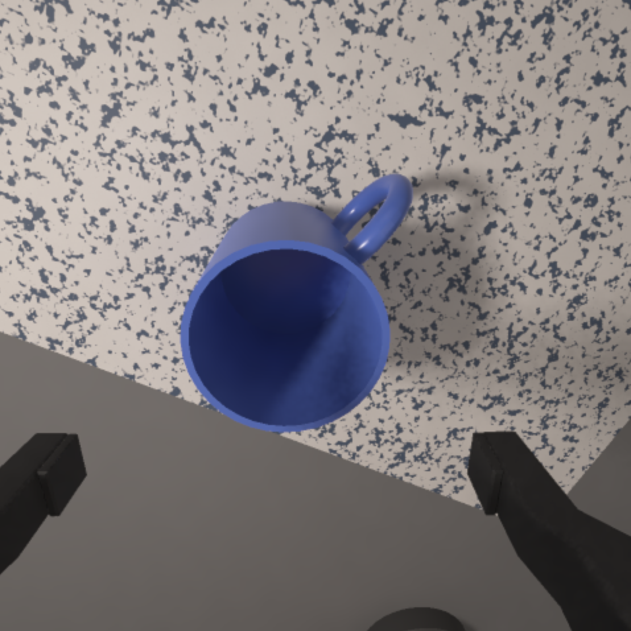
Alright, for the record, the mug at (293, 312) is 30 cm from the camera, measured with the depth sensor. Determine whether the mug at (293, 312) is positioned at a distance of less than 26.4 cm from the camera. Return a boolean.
false
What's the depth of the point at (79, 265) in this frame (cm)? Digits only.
28.7
